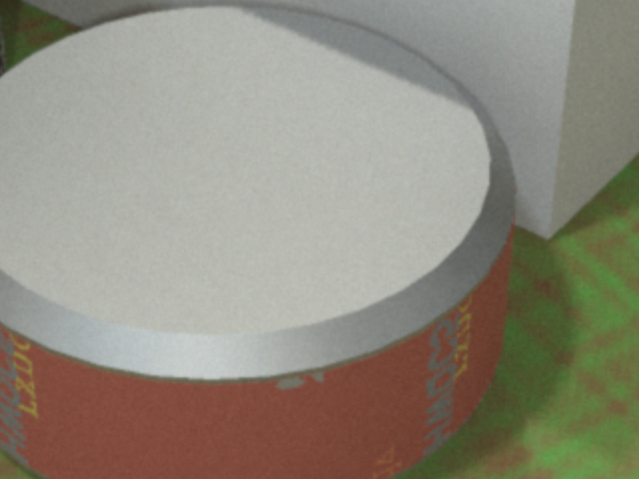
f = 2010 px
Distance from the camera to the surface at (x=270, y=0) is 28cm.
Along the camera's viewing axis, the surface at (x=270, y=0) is 28cm out.
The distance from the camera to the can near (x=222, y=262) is 22cm.
